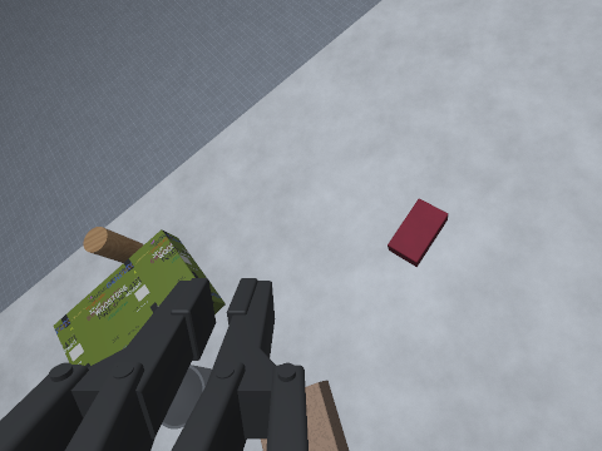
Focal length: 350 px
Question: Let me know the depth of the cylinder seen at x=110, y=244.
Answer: 55 centimeters.

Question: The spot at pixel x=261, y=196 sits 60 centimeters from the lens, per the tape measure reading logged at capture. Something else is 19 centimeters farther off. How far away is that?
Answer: 79 centimeters.

